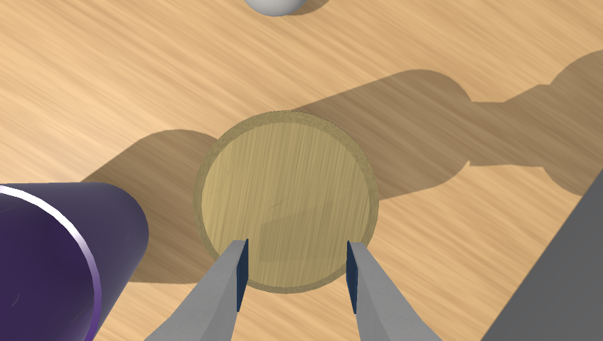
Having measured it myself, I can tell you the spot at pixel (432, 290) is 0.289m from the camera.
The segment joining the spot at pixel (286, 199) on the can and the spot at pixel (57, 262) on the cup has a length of 0.194m.
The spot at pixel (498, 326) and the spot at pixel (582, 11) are 0.739m apart.
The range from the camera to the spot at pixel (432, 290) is 0.289m.
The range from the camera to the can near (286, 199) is 0.159m.
